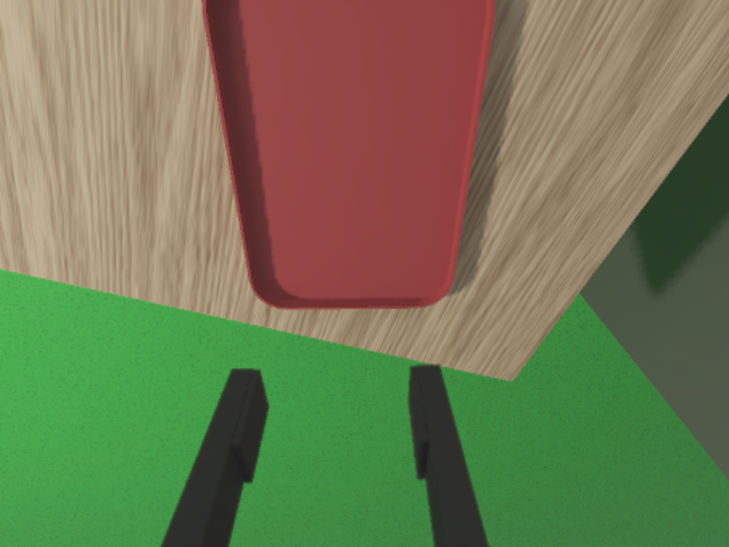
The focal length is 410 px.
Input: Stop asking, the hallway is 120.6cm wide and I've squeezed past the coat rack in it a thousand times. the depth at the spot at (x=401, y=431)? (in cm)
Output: 177.4
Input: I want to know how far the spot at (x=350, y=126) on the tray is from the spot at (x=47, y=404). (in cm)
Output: 189.6
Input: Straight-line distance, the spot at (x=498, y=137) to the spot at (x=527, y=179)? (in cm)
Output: 4.5
